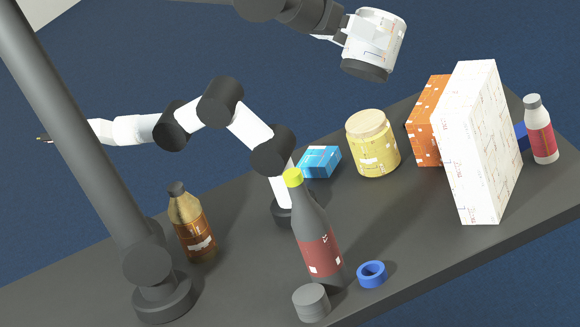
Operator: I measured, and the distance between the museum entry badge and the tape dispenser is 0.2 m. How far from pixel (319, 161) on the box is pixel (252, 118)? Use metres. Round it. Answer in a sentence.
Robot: It comes to 0.2 m.
